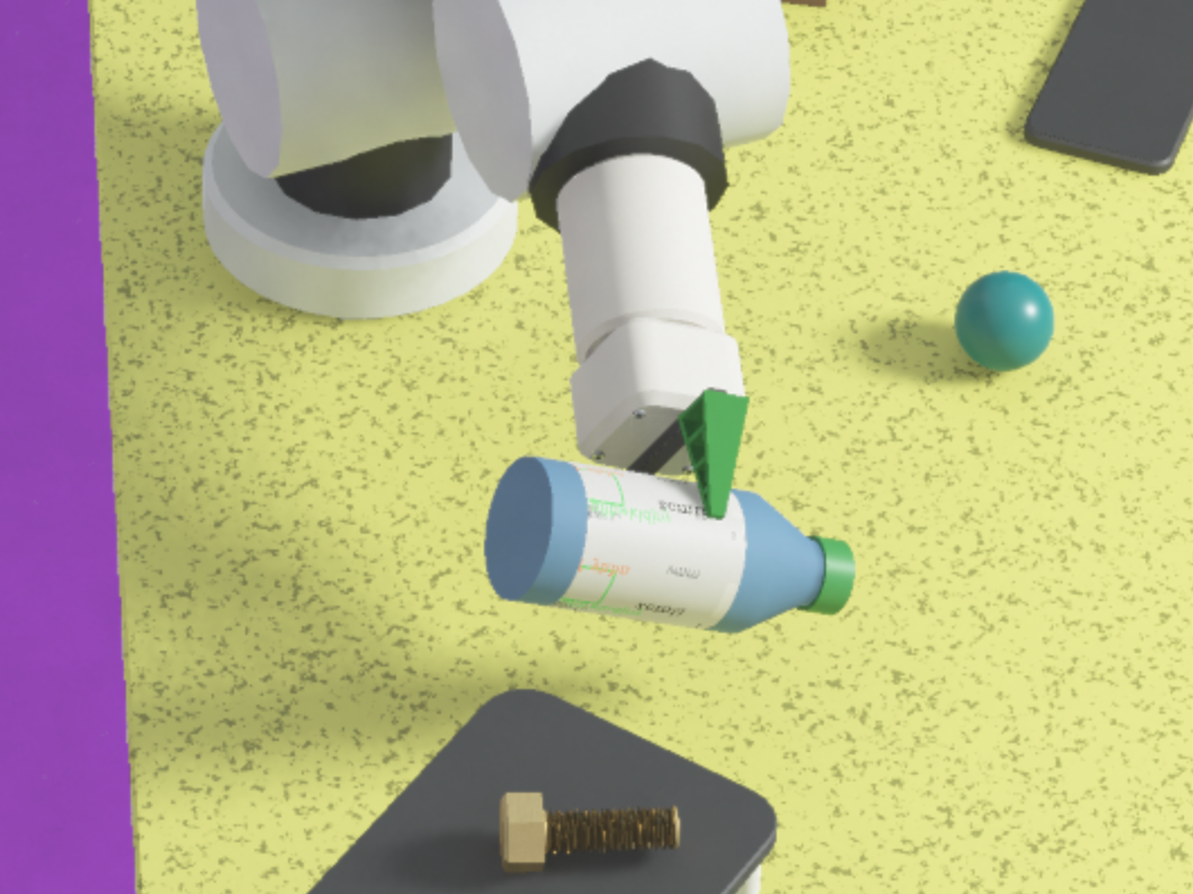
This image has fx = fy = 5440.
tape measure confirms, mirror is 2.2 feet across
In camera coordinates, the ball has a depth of 7.5 feet.
